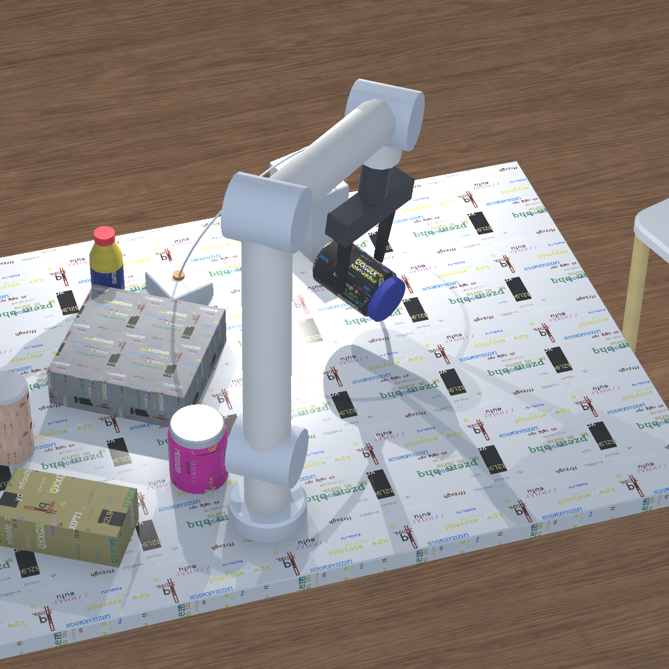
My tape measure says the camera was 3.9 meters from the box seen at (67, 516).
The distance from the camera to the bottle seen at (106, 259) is 4.32 meters.
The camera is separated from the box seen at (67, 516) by 3.9 meters.
